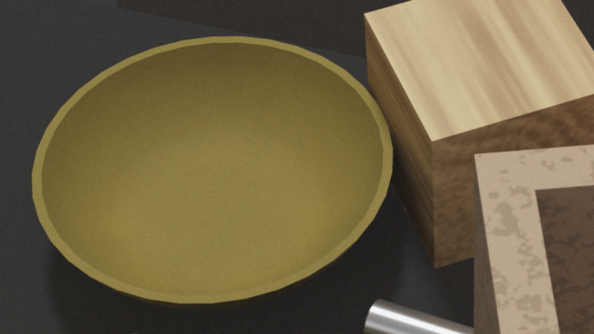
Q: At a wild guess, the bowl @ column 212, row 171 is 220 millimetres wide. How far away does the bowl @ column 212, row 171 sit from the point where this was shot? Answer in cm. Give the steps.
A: Physical size ≈ 11.3 cm
Endpoints: (32, 173), (391, 173)
Apparent size = 391 - 32 = 359 px
Focal length ≈ 1830 px
Distance = focal length · physical size / apparent size = 1830 · 11.3 / 359 = 57.6 cm
